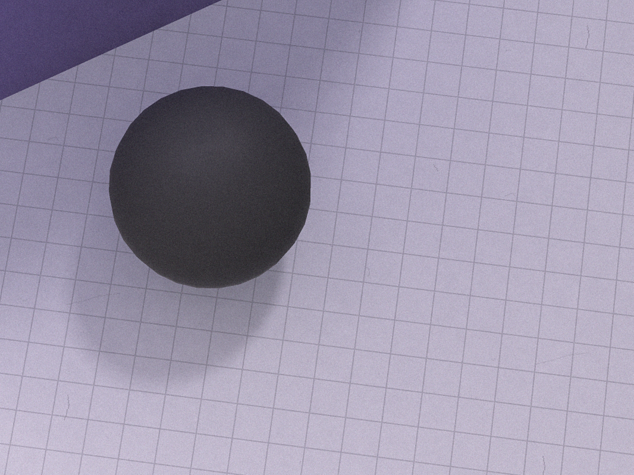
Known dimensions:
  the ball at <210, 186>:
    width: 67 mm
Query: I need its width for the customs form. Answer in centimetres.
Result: 6.7 centimeters
